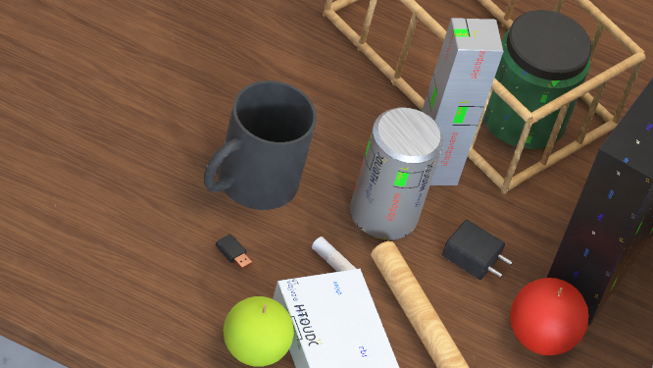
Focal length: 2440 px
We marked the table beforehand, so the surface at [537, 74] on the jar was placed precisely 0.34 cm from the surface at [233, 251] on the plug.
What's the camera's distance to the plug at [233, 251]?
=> 2.24 m.
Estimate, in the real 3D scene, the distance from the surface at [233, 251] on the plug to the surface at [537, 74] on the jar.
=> 0.34 cm can't be right. It looks like about 0.34 m.
